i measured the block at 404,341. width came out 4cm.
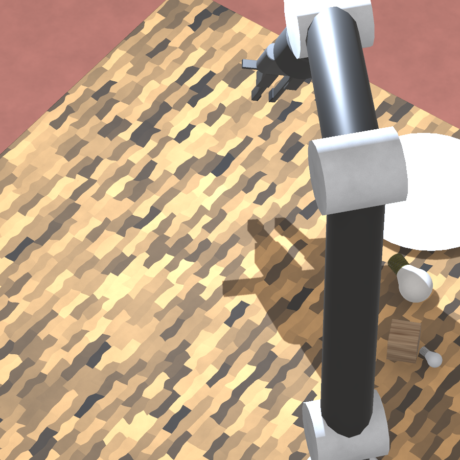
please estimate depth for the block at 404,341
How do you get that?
True size = 4.0 cm, as given
Edges: (388, 338), (419, 343)
Size in the image = sqrt((419 - 388)**2 + (343 - 338)**2) = 31 px
Focal length ~ 2340 px
Distance from the camera = focal length * true size / size in the image = 2340 * 4.0 / 31 = 301.9 cm
